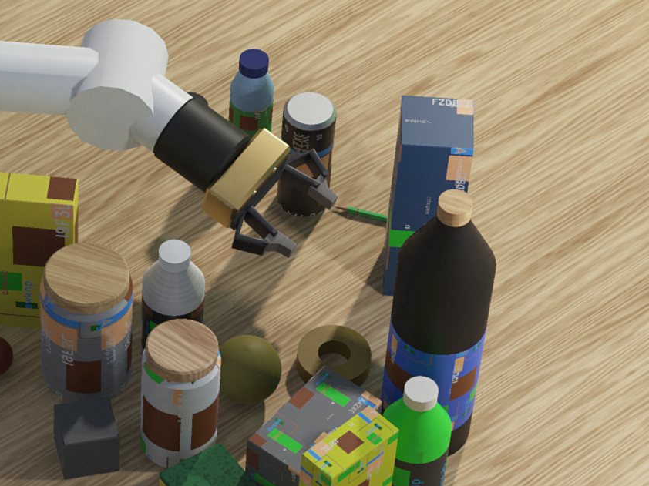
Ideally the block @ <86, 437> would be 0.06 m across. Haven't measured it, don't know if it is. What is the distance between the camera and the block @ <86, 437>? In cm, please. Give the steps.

True size ≈ 6.0 cm
Endpoints: (54, 442), (118, 432)
Size in pixels = √((118 - 54)² + (442 - 432)²) = 65 px
Focal length ≈ 2840 px
Distance = focal length · true size / size in pixels = 2840 · 6.0 / 65 = 262.2 cm
